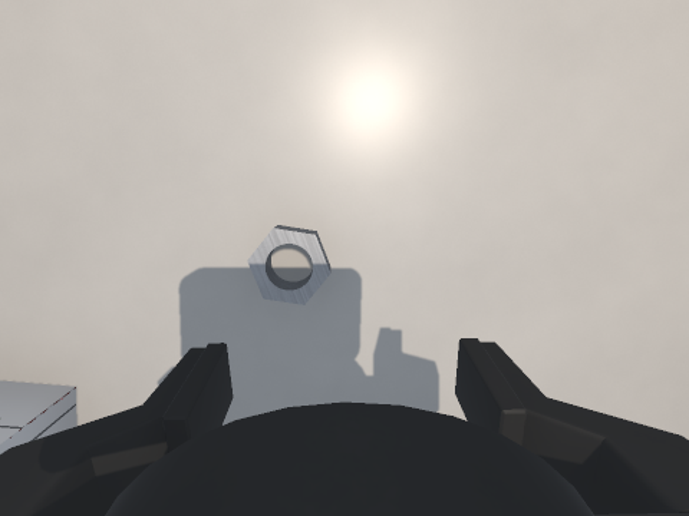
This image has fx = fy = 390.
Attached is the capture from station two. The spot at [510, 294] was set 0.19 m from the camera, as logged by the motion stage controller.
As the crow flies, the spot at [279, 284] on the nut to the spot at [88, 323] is 0.096 m.
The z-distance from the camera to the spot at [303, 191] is 0.178 m.
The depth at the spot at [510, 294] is 0.19 m.
